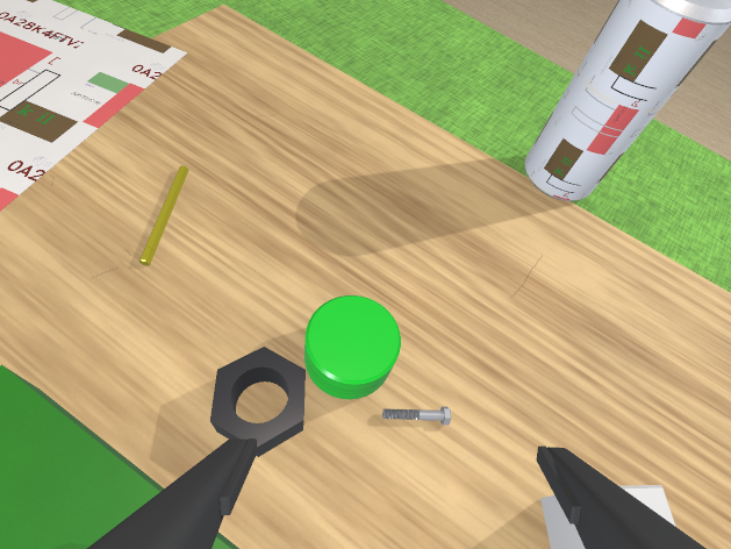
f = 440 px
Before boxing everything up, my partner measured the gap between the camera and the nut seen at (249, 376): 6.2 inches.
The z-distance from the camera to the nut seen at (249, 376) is 6.2 inches.
